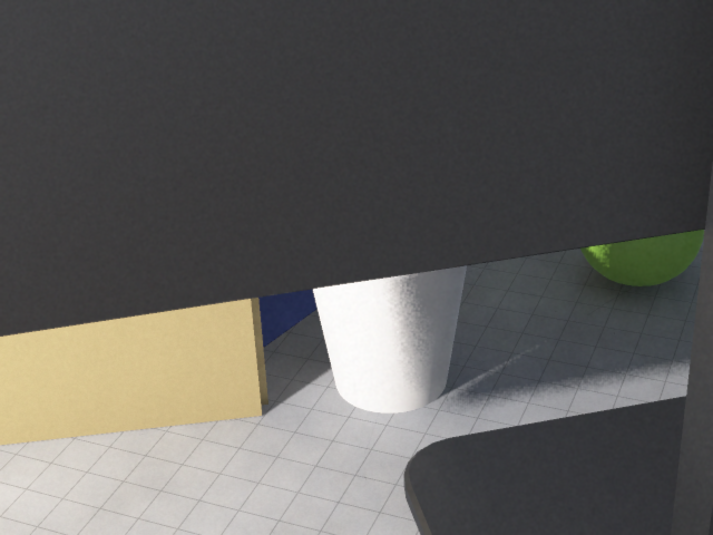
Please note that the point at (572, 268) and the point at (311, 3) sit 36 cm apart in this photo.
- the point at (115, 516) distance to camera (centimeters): 50.1
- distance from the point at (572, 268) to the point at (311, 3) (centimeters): 36
